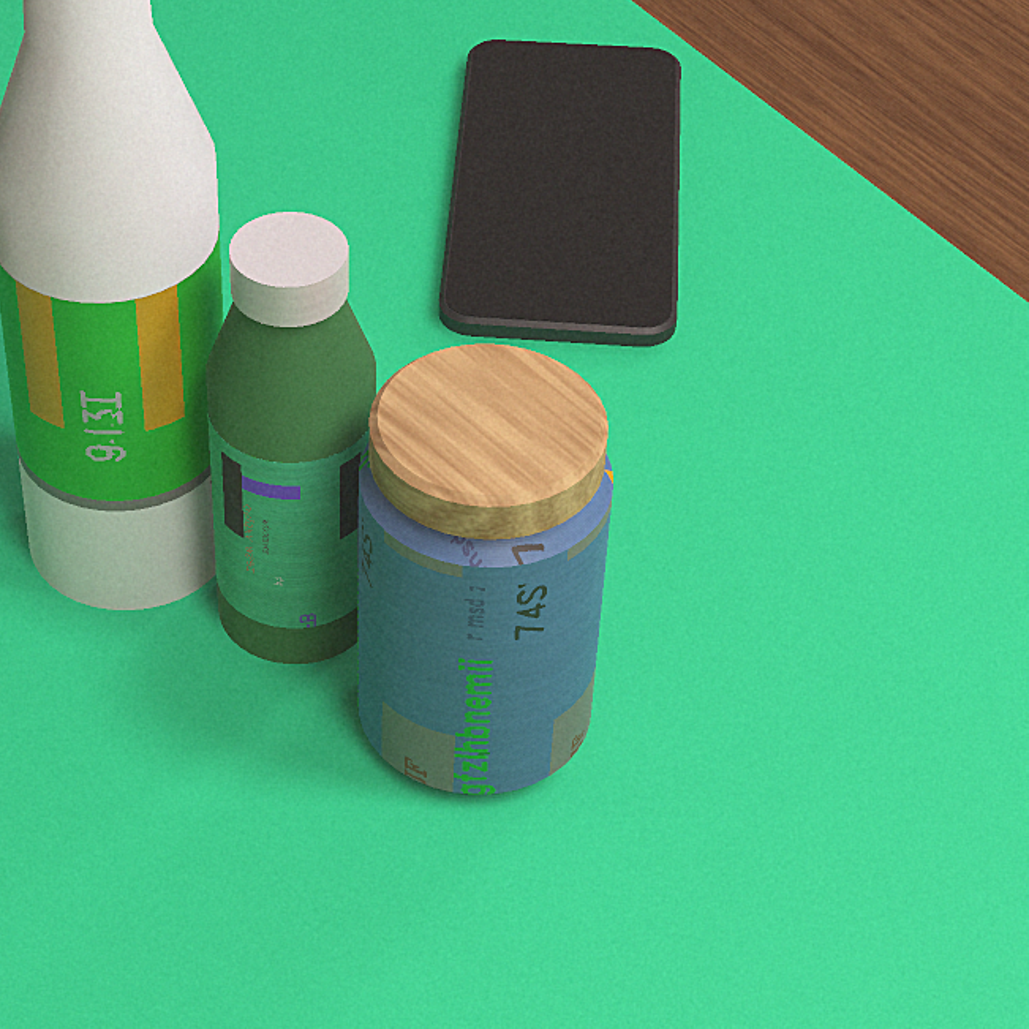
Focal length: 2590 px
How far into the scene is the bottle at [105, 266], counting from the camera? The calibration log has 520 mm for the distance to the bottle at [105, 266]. 520 mm
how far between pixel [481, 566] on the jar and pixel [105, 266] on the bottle 98 mm
